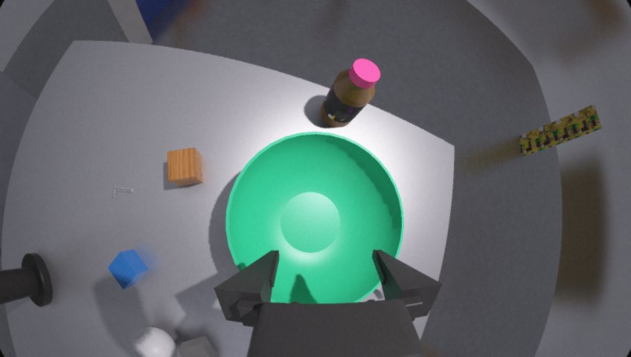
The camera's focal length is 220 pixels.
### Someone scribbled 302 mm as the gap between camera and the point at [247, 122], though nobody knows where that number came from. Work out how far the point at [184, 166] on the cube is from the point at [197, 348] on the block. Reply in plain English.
Straight-line distance, the point at [184, 166] on the cube to the point at [197, 348] on the block: 207 mm.

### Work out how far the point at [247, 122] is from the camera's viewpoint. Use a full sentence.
Relative to the camera, the point at [247, 122] sits at a depth of 265 mm.

